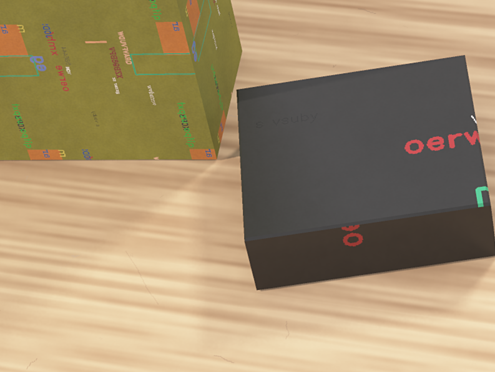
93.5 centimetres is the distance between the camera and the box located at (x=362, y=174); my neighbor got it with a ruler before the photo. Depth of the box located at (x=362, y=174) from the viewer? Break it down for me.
Distance ≈ 93.5 cm (your figure)
So the depth is 93.5 cm.
